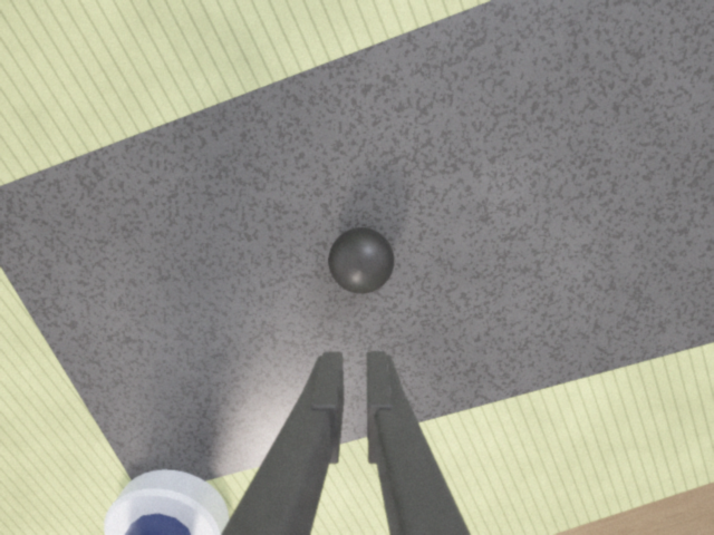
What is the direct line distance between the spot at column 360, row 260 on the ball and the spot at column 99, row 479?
approximately 0.286 m
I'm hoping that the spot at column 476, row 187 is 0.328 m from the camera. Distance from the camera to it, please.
approximately 0.22 m
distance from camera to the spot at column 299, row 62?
approximately 0.203 m
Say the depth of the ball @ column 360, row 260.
approximately 0.192 m
